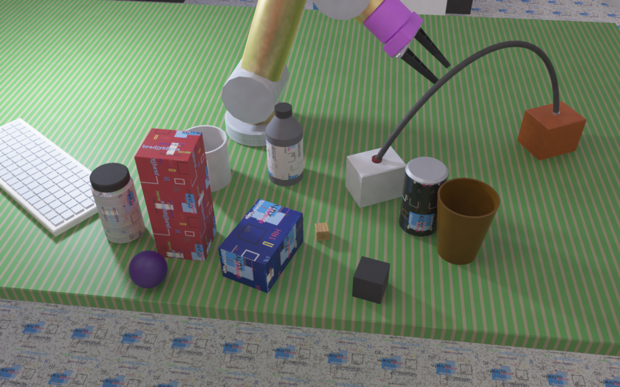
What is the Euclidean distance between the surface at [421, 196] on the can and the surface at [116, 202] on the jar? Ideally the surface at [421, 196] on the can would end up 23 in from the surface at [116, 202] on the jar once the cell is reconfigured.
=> 18.4 in
